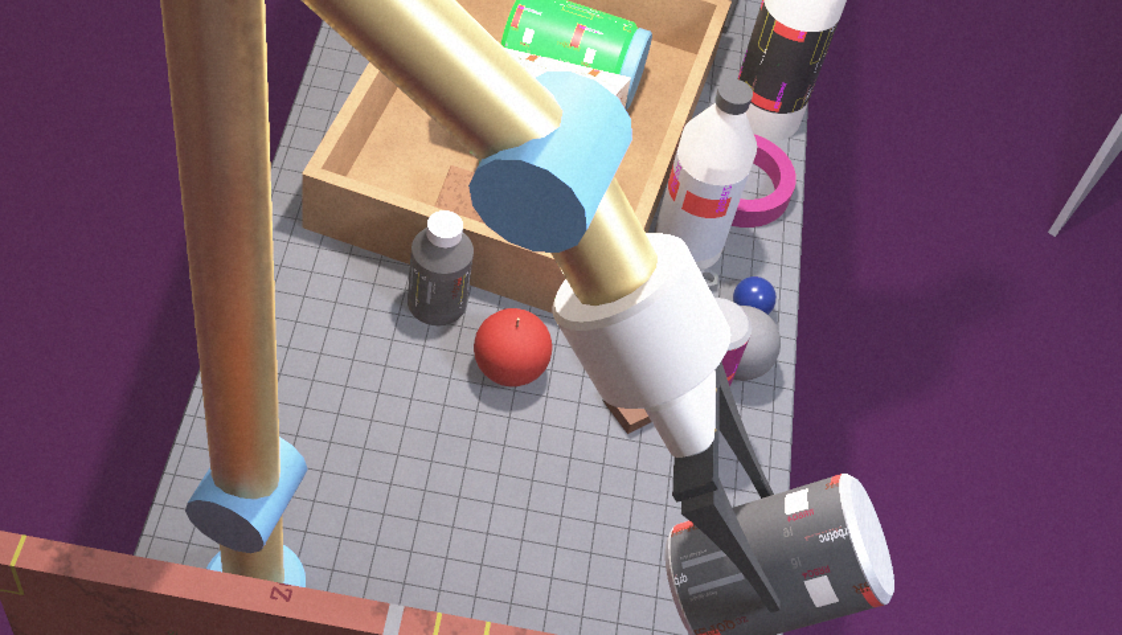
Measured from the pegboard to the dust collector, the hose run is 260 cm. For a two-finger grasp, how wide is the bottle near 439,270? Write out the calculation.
Distance ≈ 126.4 cm
Edge pixels: (411, 264), (470, 271)
Size in the image = √((470 − 411)² + (271 − 264)²) = 59 px
Focal length ≈ 1470 px
Actual size = distance × size in the image / focal length = 126.4 × 59 / 1470 = 5.1 cm
